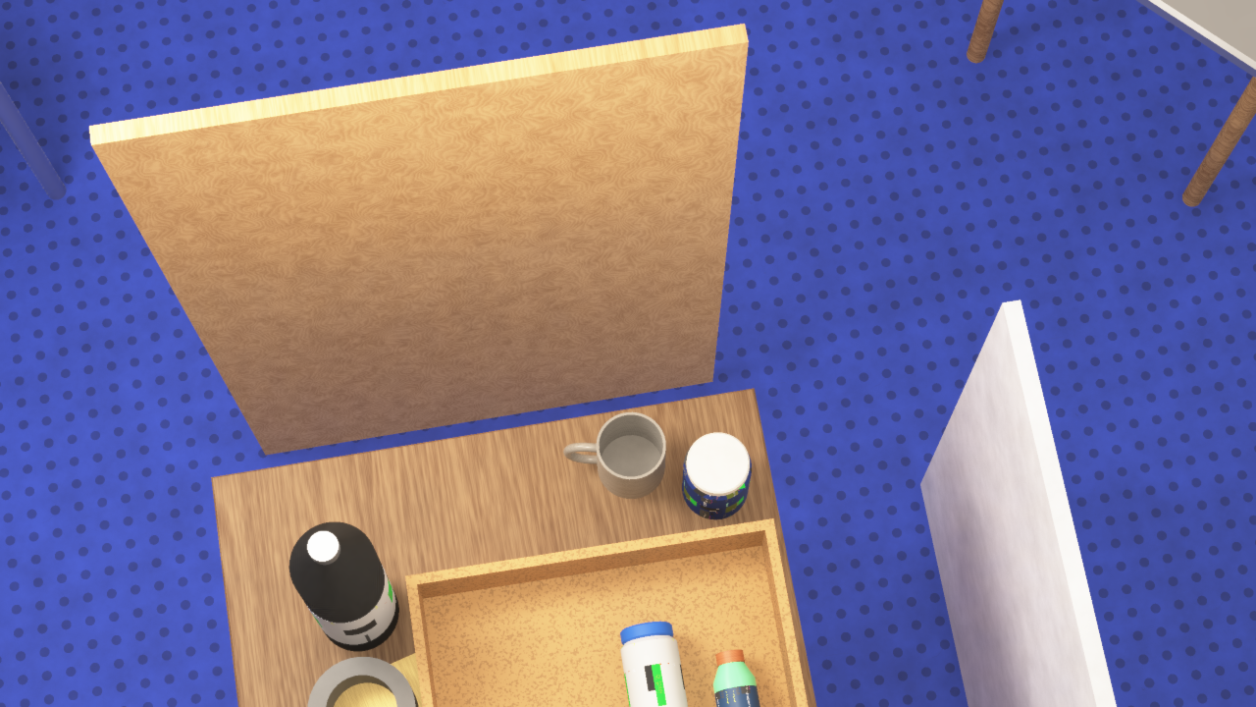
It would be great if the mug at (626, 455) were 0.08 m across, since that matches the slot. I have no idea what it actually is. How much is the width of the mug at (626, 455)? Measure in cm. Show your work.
Distance from the camera ≈ 255.2 cm
Edges: (599, 430), (662, 479)
Apparent size = sqrt((662 - 599)^2 + (479 - 430)^2) = 80 px
Focal length ≈ 2330 px
Physical size = distance from the camera * apparent size / focal length = 255.2 * 80 / 2330 = 8.8 cm
